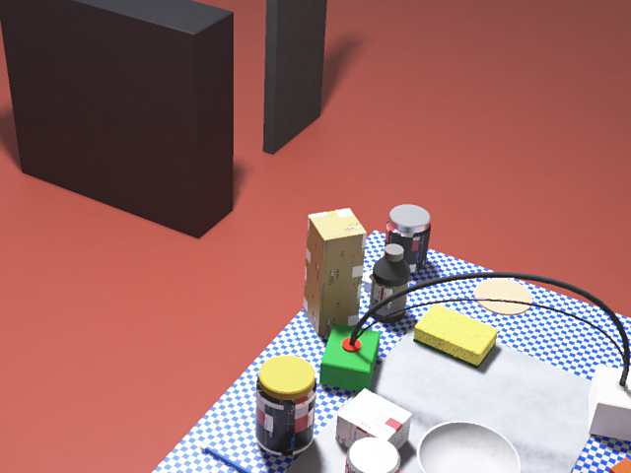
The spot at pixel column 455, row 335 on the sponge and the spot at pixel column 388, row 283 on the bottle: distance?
about 0.13m

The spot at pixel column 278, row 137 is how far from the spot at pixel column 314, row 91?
about 0.26m

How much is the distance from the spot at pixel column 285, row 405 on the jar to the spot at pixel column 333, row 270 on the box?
about 0.27m

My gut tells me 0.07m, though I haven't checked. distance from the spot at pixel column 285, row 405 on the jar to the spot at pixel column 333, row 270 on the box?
about 0.27m

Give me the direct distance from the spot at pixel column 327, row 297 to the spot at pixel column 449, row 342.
about 0.2m

